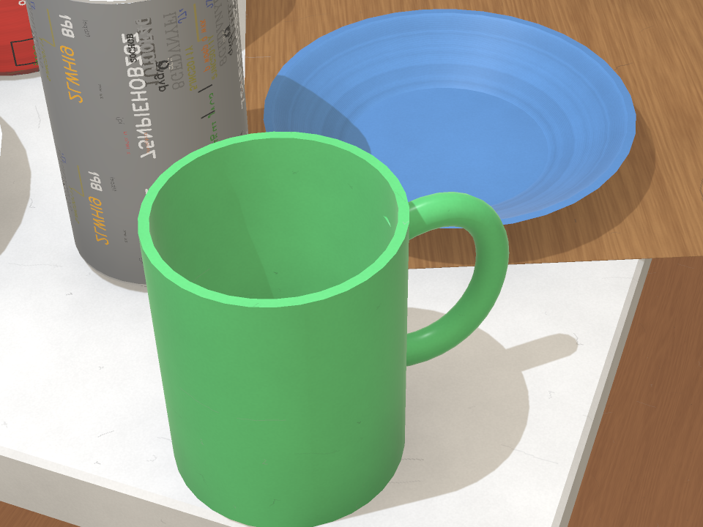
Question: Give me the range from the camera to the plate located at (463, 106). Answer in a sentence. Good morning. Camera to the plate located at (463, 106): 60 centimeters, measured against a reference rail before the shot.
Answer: The distance between the lens and the plate located at (463, 106) is 60 centimeters.

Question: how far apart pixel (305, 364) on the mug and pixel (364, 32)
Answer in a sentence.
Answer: Pixel (305, 364) on the mug and pixel (364, 32) are 26.7 centimeters apart.

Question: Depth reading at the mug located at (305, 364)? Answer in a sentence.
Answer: Along the camera's viewing axis, the mug located at (305, 364) is 38.4 centimeters out.

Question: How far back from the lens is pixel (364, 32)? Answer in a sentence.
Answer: The range from the camera to pixel (364, 32) is 61.3 centimeters.

